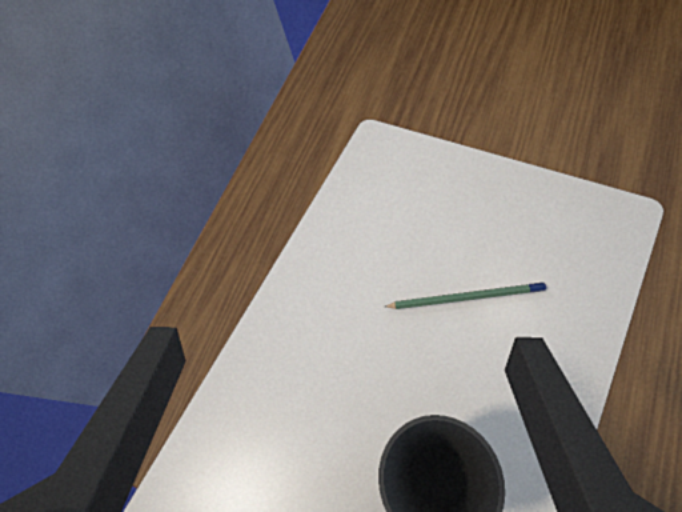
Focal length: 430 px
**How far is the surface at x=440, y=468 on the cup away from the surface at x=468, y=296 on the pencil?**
They're about 14 centimetres apart.

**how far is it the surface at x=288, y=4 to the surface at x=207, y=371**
It's about 166 centimetres.

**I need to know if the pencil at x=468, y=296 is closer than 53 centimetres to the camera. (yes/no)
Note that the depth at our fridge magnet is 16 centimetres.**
yes

